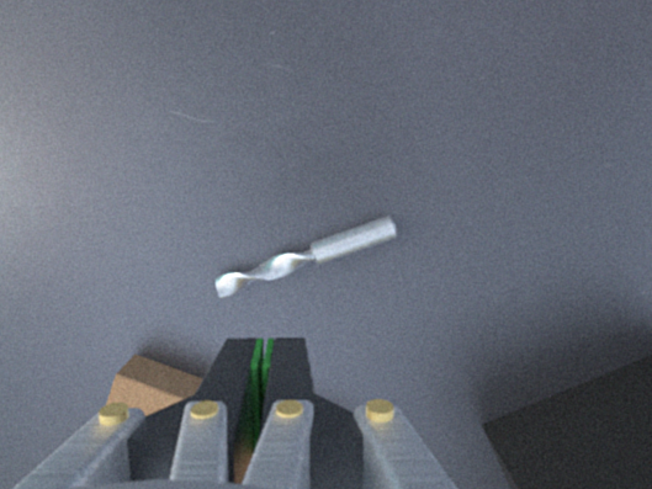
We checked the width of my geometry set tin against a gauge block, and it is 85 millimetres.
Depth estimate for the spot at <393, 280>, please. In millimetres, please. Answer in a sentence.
Measured from the camera, the spot at <393, 280> is 241 millimetres away.

